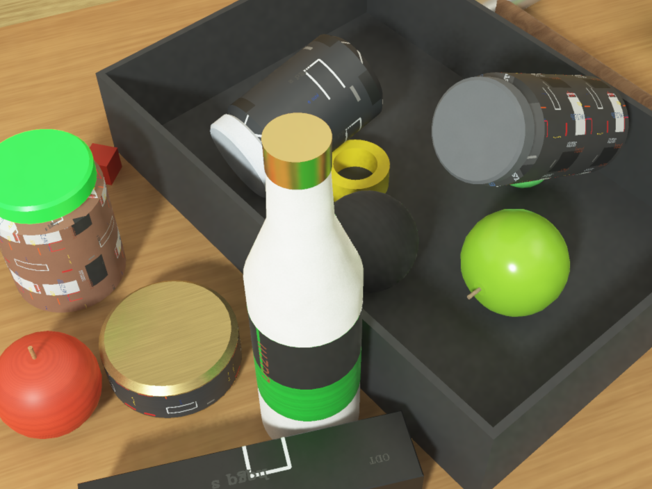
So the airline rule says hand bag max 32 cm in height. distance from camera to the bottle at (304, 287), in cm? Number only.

44.8

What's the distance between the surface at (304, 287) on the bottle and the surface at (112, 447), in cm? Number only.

19.6

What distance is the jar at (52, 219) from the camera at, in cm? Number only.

56.3

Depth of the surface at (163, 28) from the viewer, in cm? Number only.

82.3

